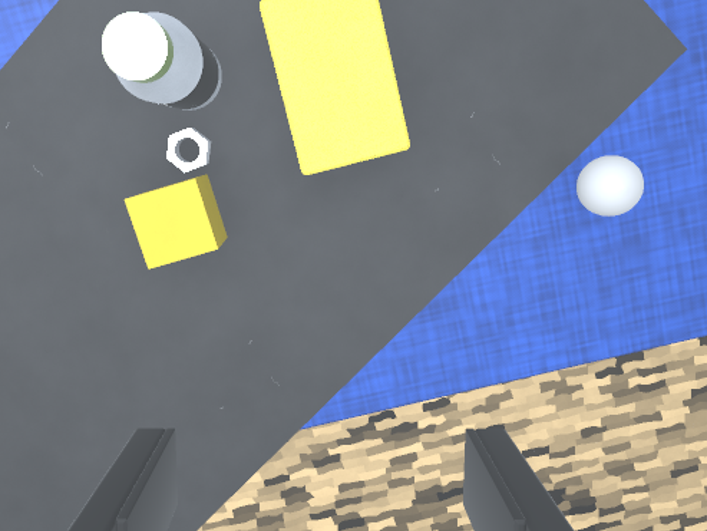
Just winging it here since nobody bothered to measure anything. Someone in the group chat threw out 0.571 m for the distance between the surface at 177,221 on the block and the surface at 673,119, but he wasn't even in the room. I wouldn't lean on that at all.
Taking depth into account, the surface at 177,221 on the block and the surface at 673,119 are 0.338 m apart.
